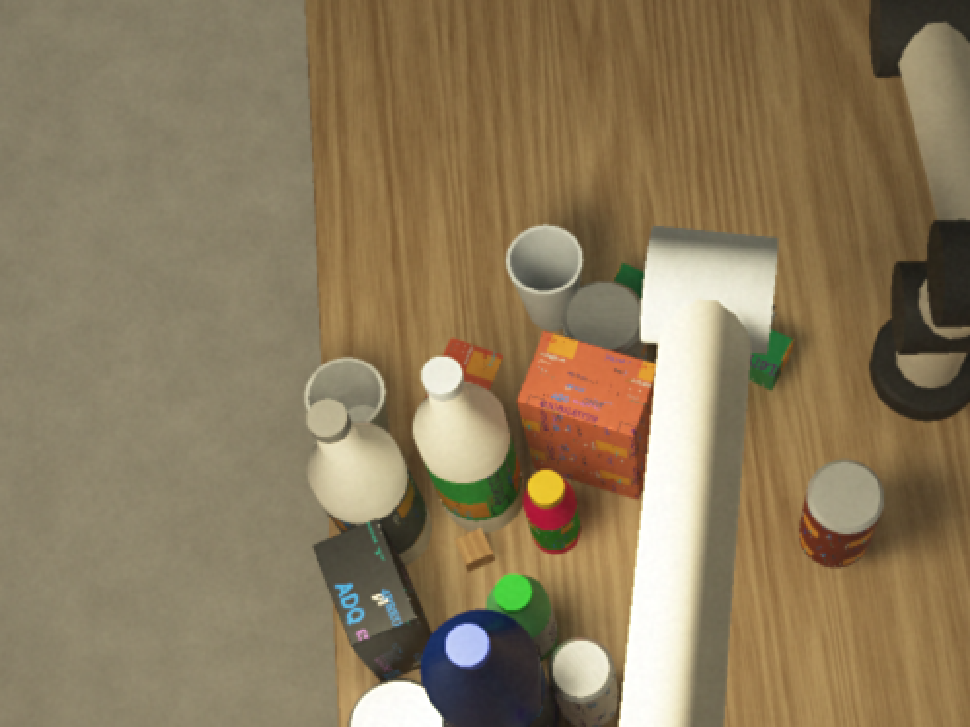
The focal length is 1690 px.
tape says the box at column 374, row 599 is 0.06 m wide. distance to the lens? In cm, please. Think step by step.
Physical size = 6.0 cm, as given
Edge pixels: (340, 617), (412, 587)
Apparent size = √((412 - 340)² + (617 - 587)²) = 78 px
Depth = focal length · physical size / apparent size = 1690 · 6.0 / 78 = 130.0 cm
